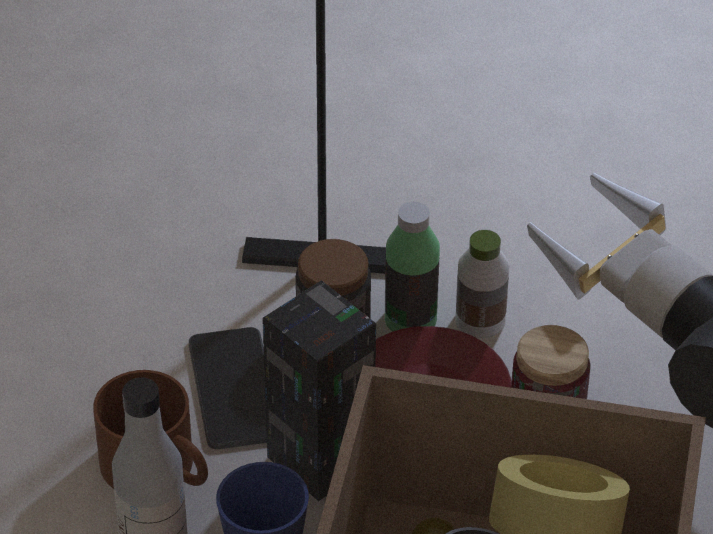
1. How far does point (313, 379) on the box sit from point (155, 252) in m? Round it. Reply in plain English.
Straight-line distance, point (313, 379) on the box to point (155, 252): 0.4 m.
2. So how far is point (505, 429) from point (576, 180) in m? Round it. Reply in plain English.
As the crow flies, point (505, 429) to point (576, 180) is 0.5 m.
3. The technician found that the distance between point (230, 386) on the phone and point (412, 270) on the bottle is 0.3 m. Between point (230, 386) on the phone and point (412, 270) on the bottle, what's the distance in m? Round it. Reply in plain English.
Taking depth into account, point (230, 386) on the phone and point (412, 270) on the bottle are 0.3 m apart.
